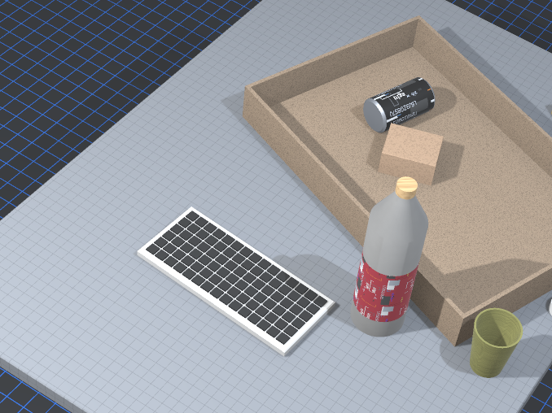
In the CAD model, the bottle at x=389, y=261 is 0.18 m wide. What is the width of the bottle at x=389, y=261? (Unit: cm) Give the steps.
Physical span ~ 18.0 cm (from the question)
No estimate is needed, so the answer is 18.0 cm.
